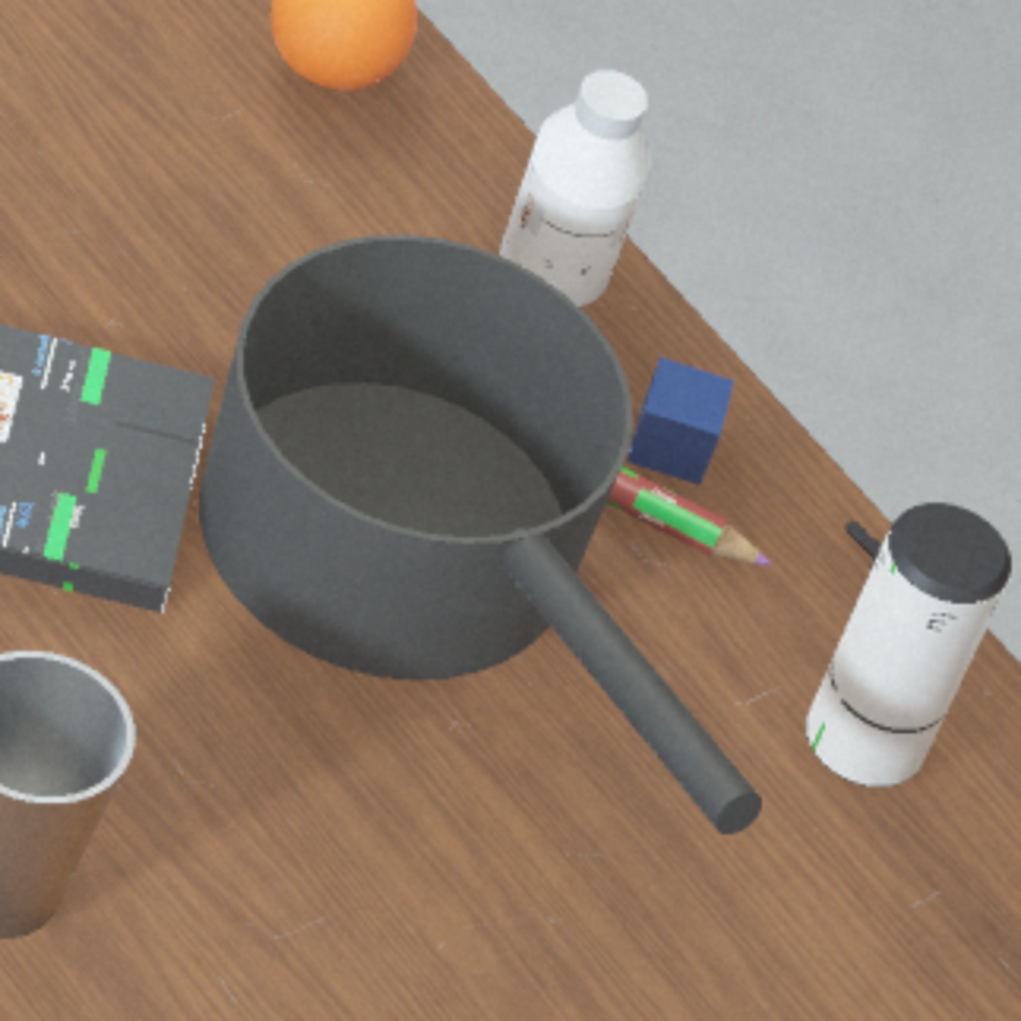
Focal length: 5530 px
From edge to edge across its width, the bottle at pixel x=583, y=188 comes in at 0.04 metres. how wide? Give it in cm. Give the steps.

Real size ~ 4.0 cm (your figure)
There's nothing to calculate: the width is 4.0 cm.
